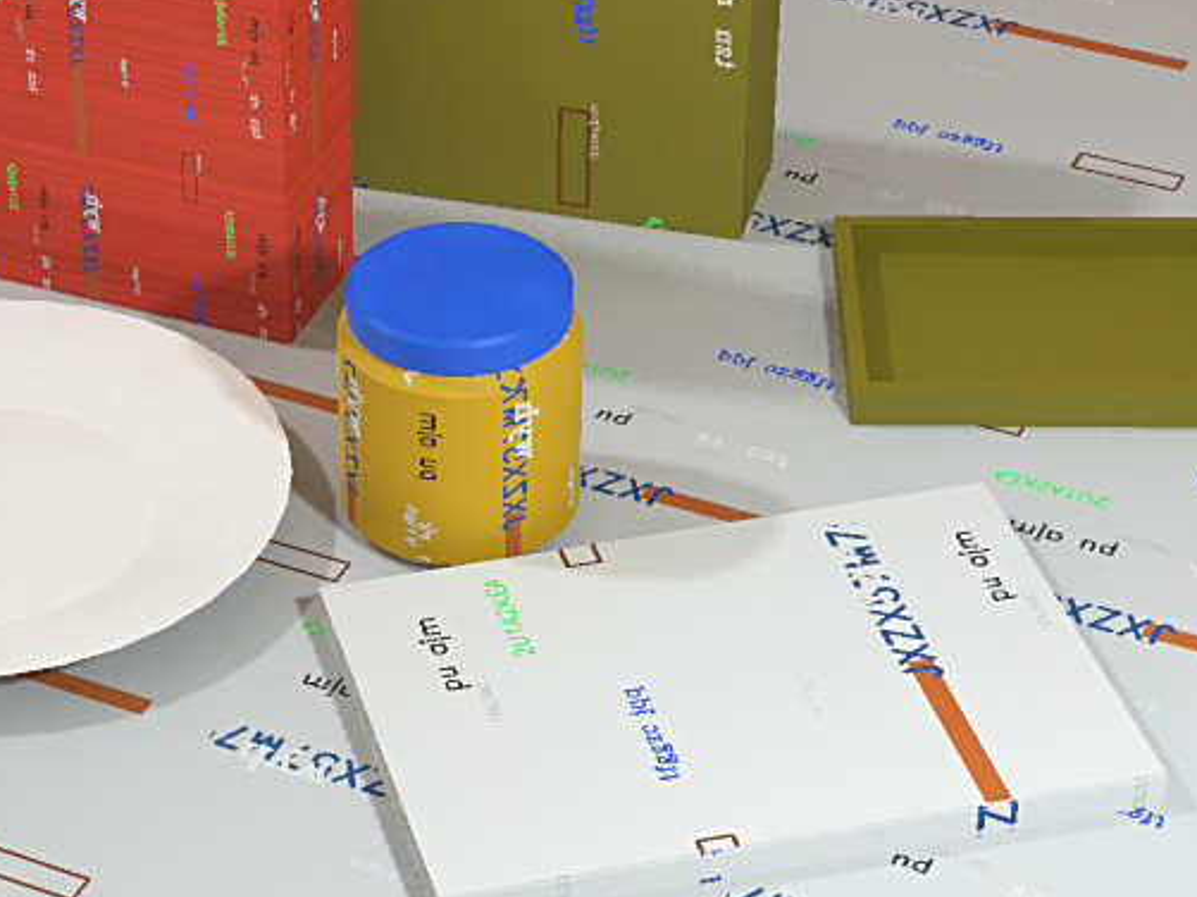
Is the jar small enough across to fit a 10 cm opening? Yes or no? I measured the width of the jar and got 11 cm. No
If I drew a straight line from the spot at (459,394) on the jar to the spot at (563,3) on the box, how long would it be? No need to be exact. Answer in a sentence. It comes to 32 cm.
